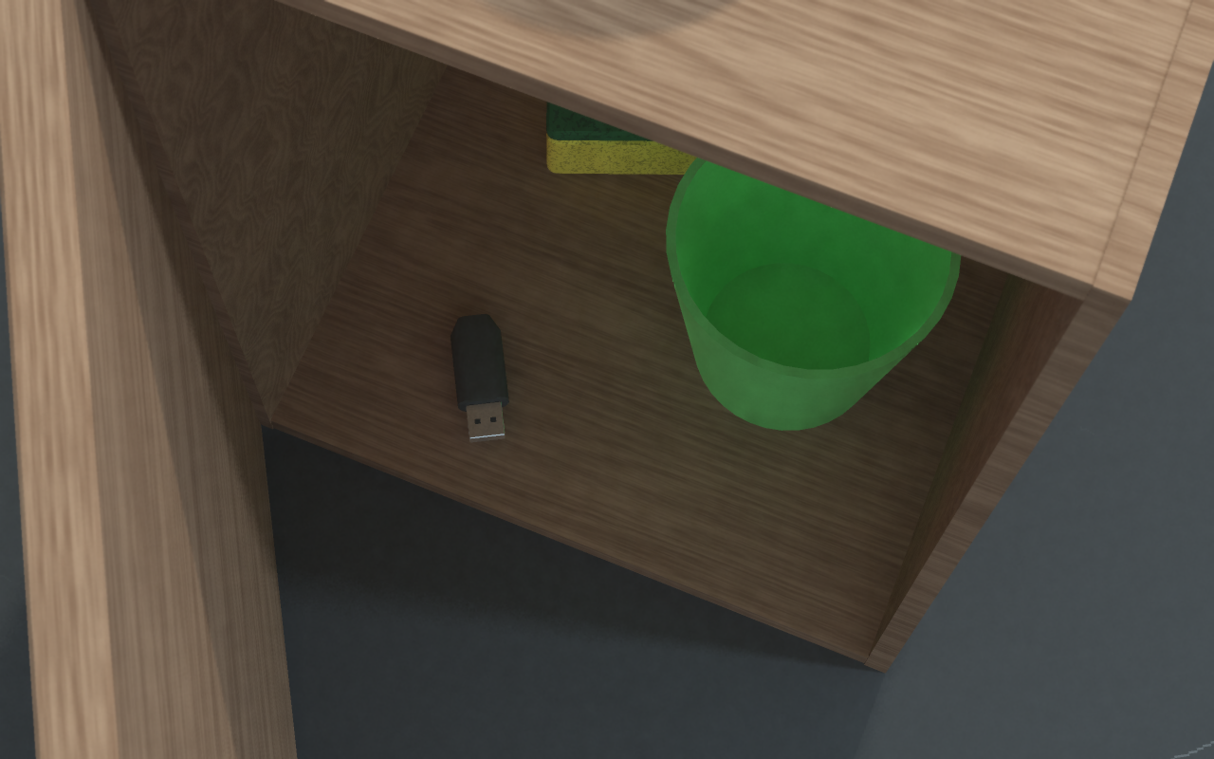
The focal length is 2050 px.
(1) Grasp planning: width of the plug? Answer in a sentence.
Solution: The true width of the plug is 17 millimeters.
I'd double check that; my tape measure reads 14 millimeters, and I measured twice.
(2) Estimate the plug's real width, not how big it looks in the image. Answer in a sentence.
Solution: Edge to edge, the plug spans 14 millimeters.
